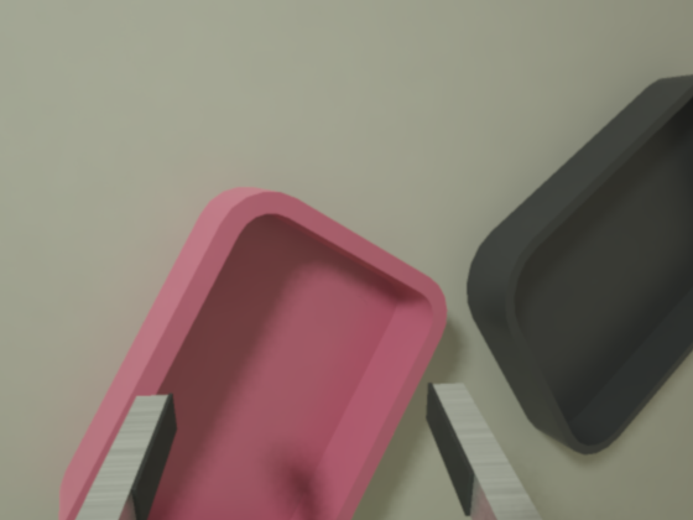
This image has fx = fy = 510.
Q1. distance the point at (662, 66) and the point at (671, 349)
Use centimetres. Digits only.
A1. 17

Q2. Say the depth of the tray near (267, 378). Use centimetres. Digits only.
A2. 22

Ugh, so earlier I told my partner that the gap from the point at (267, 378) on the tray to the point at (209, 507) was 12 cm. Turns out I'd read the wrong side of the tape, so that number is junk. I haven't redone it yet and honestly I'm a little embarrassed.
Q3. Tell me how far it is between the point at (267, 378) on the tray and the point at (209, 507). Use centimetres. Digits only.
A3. 6

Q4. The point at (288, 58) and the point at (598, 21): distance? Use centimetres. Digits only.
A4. 18

